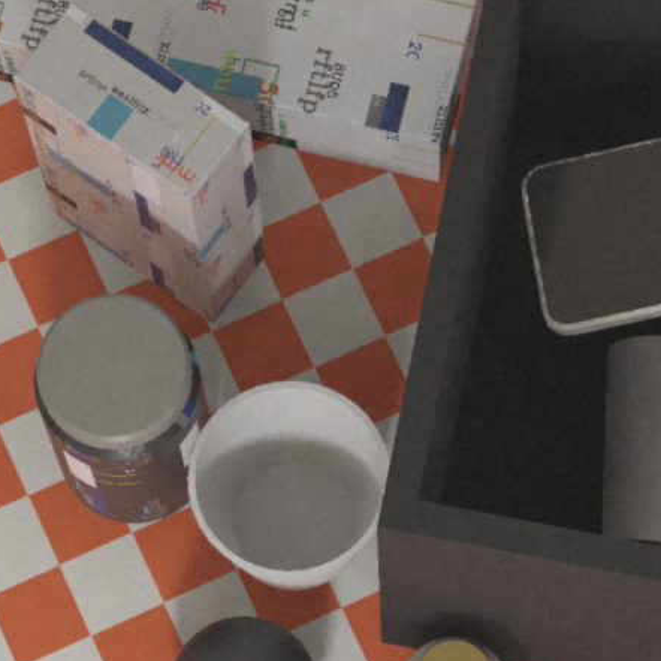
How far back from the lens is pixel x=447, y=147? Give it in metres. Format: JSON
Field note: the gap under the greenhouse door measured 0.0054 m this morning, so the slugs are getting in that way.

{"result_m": 1.68}

